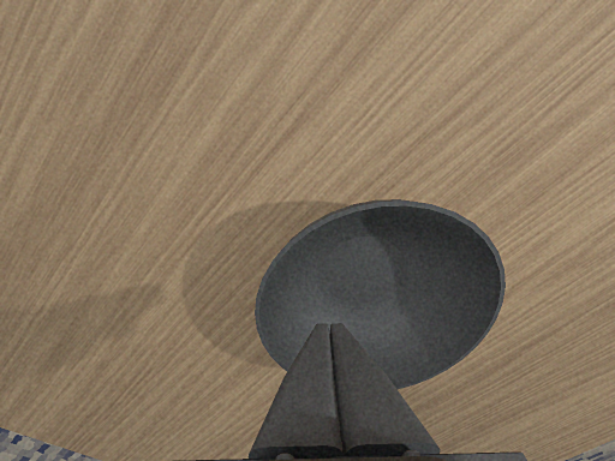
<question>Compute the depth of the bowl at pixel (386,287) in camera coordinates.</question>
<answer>25.2 cm</answer>
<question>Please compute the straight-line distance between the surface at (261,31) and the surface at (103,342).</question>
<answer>30.1 cm</answer>
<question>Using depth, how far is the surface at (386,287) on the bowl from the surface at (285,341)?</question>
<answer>9.9 cm</answer>
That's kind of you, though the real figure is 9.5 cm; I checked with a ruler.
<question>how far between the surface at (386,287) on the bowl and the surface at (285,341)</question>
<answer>9.5 cm</answer>
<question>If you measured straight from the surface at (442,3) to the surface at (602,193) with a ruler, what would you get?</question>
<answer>18.6 cm</answer>
